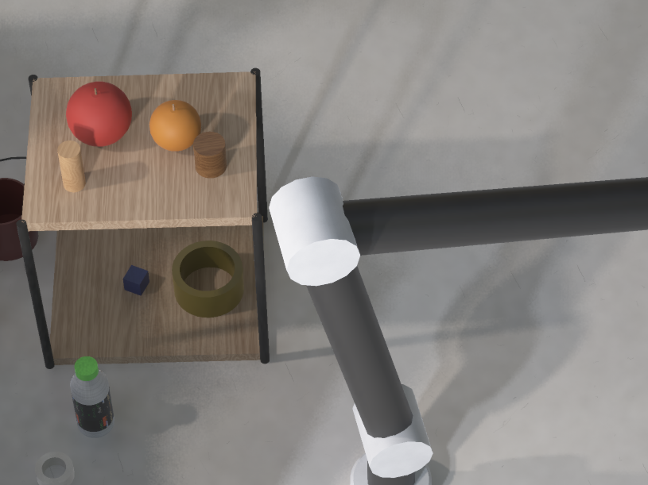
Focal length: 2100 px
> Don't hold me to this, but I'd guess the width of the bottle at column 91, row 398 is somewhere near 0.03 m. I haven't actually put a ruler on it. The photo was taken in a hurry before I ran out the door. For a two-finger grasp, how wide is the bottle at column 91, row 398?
Around 0.05 m
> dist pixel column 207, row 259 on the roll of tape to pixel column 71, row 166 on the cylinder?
Around 0.38 m
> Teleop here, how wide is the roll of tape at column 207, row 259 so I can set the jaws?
Around 0.09 m
